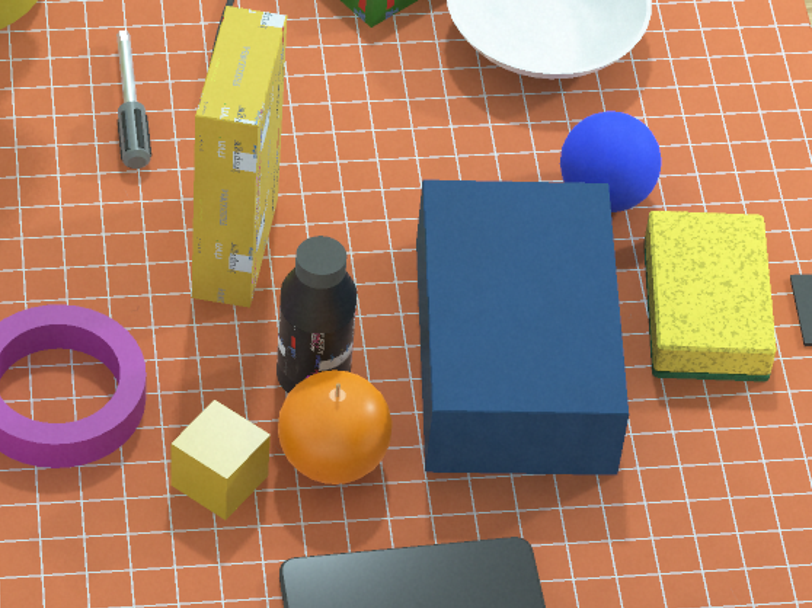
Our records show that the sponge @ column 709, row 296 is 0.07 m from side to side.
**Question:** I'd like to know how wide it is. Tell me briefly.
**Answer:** Using the given value, 0.07 m.

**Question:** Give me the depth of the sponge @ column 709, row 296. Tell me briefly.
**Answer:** Depth: 1.85 m.

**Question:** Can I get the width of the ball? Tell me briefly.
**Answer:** 0.06 m wide.

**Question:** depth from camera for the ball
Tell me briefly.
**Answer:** 1.88 m.

